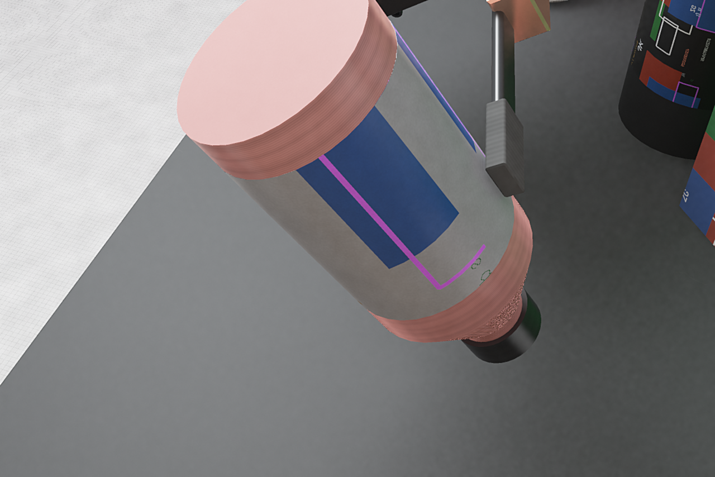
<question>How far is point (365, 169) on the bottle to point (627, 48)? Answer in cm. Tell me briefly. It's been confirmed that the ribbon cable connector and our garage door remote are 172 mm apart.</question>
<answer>Close to 48.8 cm.</answer>
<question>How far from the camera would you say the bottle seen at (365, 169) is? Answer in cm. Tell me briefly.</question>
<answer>Roughly 24.8 cm.</answer>
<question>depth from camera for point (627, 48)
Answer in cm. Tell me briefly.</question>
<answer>Maybe 68.1 cm.</answer>
